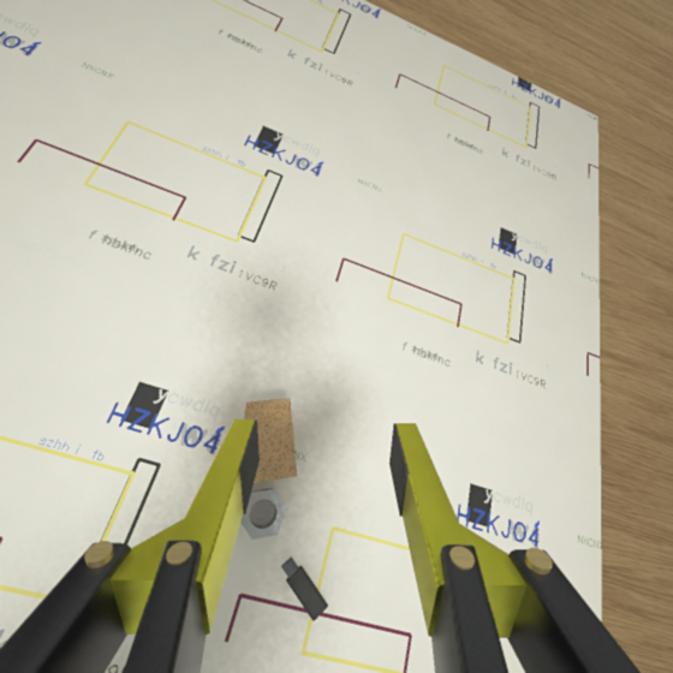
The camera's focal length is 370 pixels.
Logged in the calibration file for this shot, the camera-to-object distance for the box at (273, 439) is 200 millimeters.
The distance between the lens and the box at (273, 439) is 200 millimeters.
